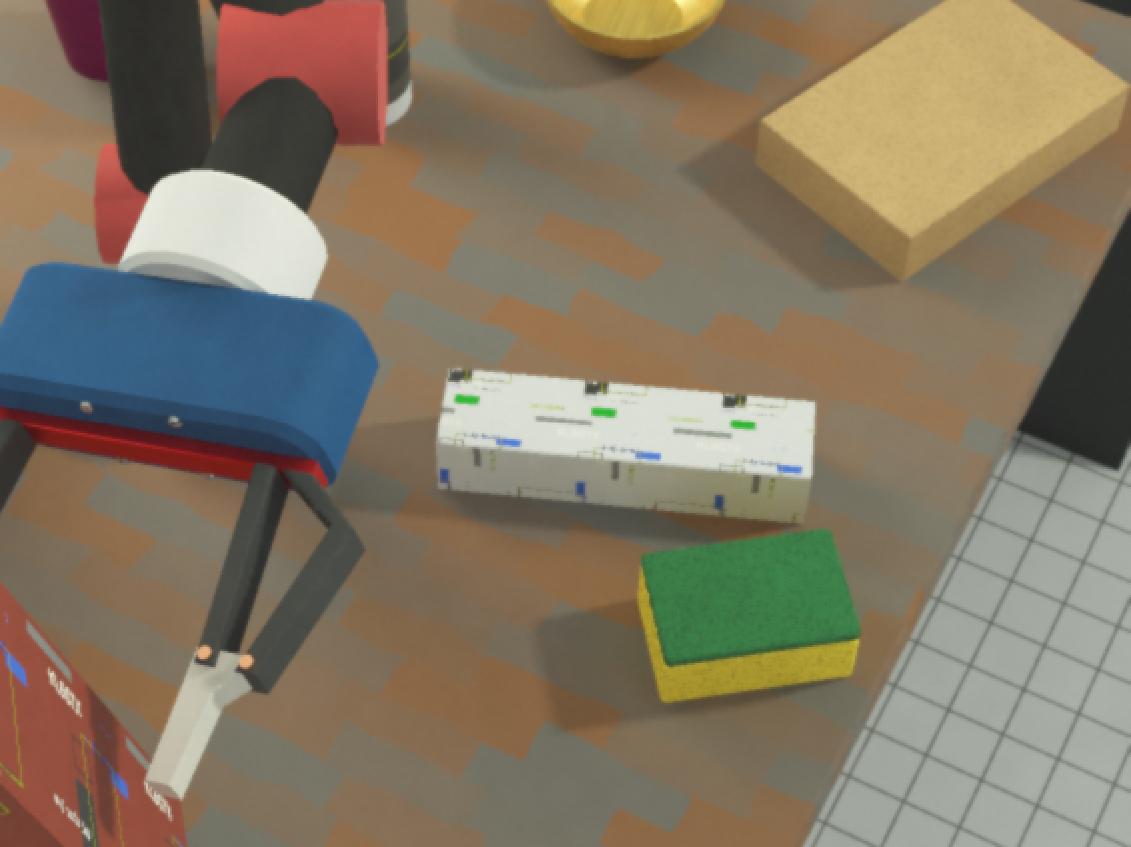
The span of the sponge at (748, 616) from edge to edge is 93 mm.
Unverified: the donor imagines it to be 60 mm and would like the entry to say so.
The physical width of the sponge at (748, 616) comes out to 93 mm.
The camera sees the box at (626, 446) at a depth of 1092 mm.
